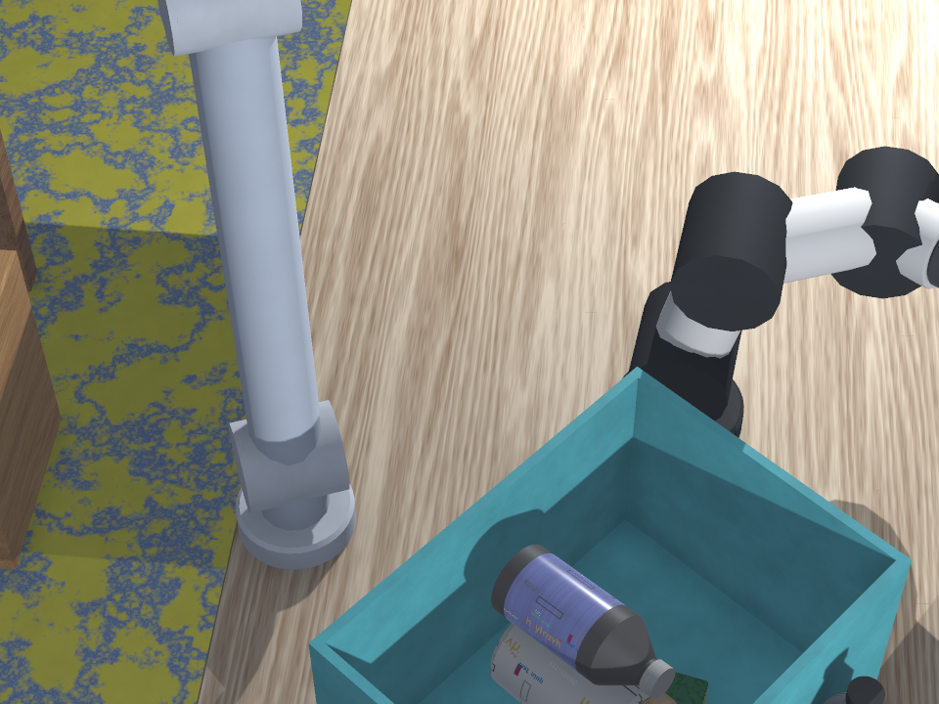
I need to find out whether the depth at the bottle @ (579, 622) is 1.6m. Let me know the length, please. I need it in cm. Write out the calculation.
Distance from the camera ≈ 163.1 cm
Opposite edges: (505, 566), (667, 688)
Apparent size = √((667 − 505)² + (688 − 566)²) = 203 px
Focal length ≈ 1970 px
True size = distance from the camera × apparent size / focal length = 163.1 × 203 / 1970 = 16.8 cm
